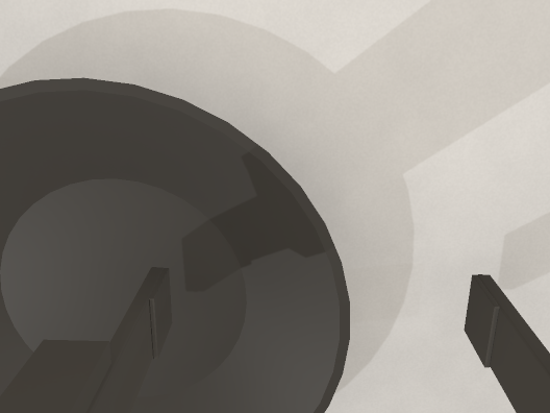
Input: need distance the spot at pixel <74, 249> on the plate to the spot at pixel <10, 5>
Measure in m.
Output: 0.072 metres
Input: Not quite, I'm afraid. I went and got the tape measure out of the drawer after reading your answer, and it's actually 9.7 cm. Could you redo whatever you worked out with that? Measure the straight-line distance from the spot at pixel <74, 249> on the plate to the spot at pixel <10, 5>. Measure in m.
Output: 0.097 metres
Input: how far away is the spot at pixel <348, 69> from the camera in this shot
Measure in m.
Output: 0.207 metres
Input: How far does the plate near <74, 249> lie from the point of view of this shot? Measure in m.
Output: 0.232 metres
